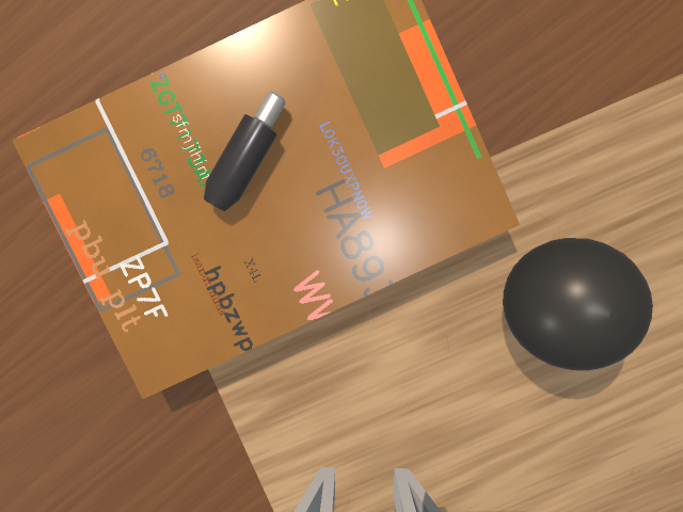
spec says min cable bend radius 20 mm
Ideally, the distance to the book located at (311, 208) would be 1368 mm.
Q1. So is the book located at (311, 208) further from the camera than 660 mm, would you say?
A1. No.

